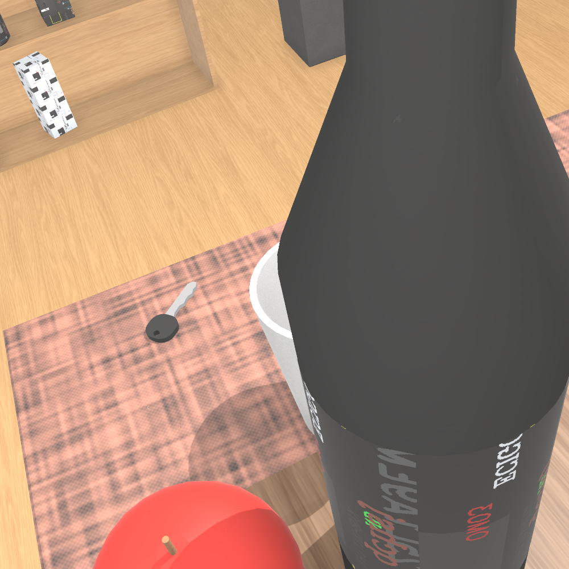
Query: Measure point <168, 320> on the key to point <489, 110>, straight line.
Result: Taking depth into account, point <168, 320> on the key and point <489, 110> are 12.4 inches apart.
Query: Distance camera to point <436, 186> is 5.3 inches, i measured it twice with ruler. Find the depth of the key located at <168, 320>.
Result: The depth of the key located at <168, 320> is 16.6 inches.
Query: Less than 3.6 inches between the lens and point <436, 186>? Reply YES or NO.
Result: NO
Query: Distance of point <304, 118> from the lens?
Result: Point <304, 118> sits 69.5 inches from the camera.
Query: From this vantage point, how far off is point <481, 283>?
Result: The distance between the lens and point <481, 283> is 5.6 inches.
